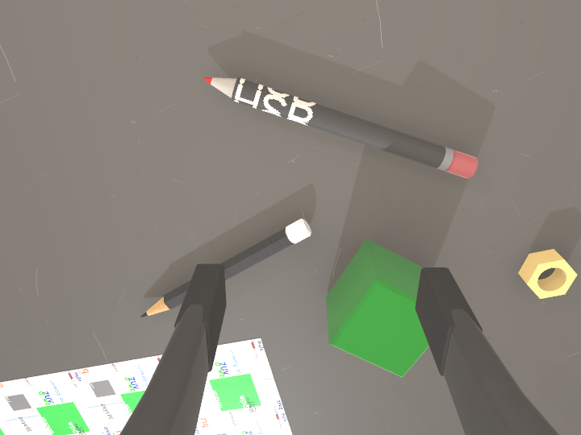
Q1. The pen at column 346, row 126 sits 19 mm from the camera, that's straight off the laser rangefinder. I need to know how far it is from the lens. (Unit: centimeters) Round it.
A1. Roughly 19 cm. The 19 mm figure must have the wrong number or unit.

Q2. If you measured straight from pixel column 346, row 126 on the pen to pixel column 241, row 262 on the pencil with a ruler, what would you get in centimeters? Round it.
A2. 8 cm.

